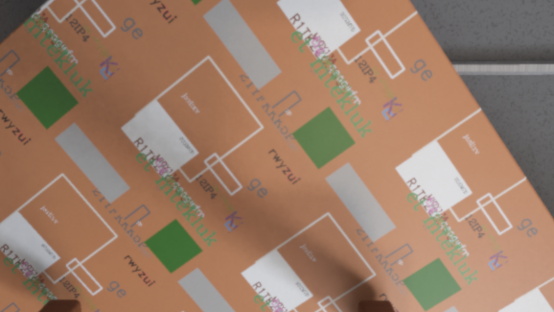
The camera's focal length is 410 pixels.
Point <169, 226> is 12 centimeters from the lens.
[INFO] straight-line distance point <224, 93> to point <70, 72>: 4.3 centimeters
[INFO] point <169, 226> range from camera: 12 centimeters
